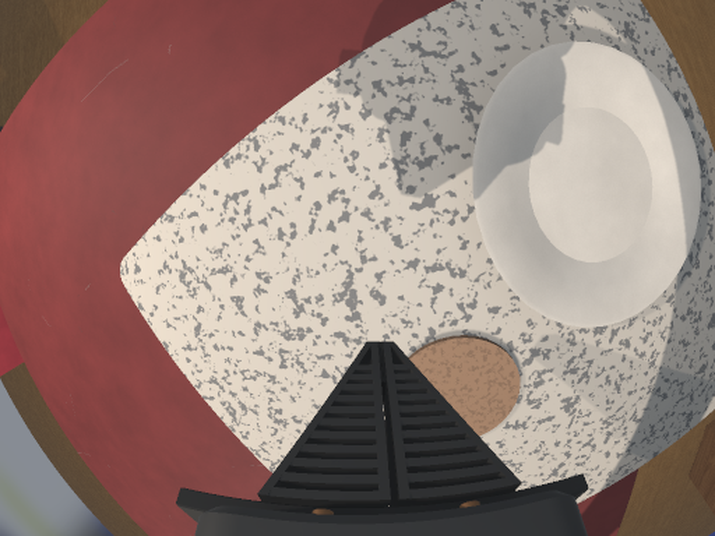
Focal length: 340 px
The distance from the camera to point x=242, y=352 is 222 millimeters.
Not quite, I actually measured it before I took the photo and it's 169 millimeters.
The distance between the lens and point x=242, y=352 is 169 millimeters.
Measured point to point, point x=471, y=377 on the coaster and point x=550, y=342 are 44 millimeters apart.
